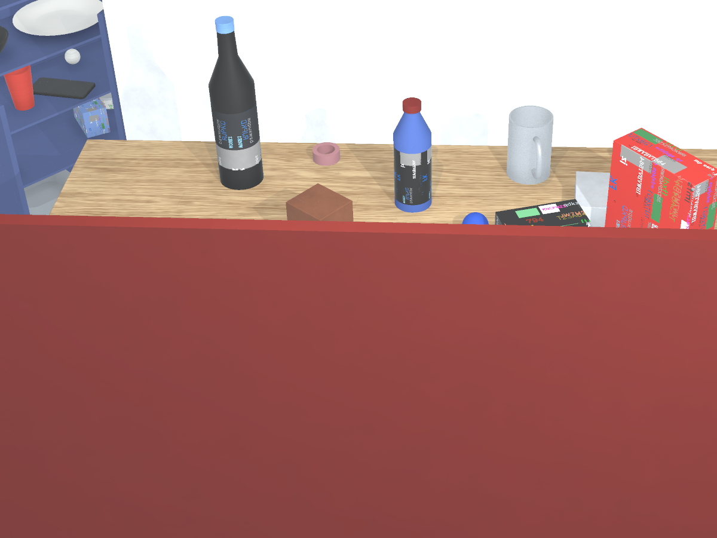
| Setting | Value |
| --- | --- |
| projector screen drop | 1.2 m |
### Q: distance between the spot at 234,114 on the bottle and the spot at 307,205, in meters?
roughly 0.2 m

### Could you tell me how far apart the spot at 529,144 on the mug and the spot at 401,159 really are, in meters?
approx 0.2 m

